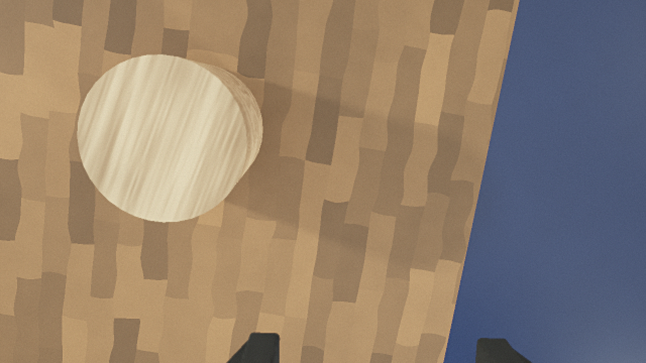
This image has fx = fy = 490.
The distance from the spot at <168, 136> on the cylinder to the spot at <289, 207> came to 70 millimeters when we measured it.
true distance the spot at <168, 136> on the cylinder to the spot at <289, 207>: 70 millimeters
